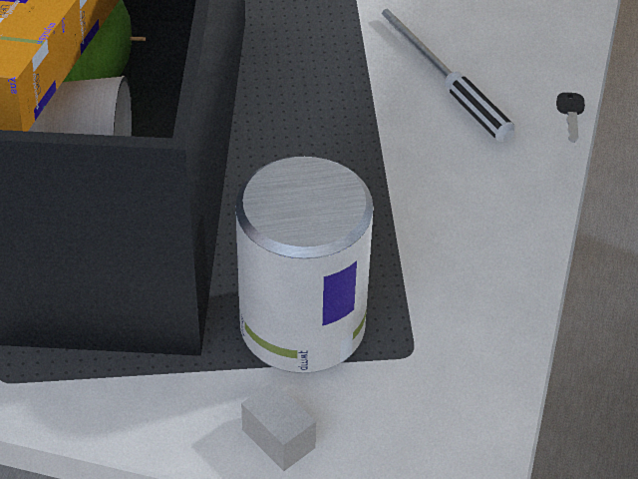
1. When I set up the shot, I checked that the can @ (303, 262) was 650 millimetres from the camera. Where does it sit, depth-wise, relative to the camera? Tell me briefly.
650 millimetres, as you mentioned.
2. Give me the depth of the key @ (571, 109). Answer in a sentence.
The camera is 846 millimetres from the key @ (571, 109).
